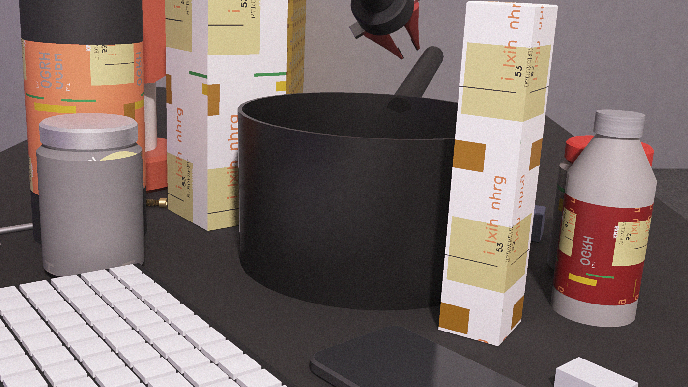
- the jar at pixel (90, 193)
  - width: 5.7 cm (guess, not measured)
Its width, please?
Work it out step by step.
Depth ≈ 53.0 cm
Edge pixels: (38, 197), (142, 191)
Span in the image = sqrt((142 - 38)^2 + (197 - 191)^2) = 104 px
Focal length ≈ 780 px
Physical span = depth * span in the image / focal length = 53.0 * 104 / 780 = 7.1 cm
